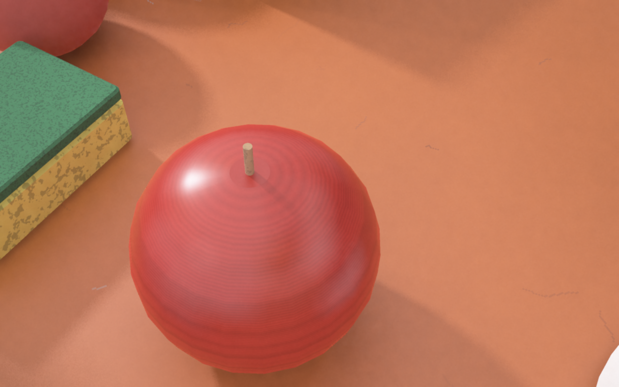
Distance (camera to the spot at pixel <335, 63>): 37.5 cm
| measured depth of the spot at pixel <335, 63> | 37.5 cm |
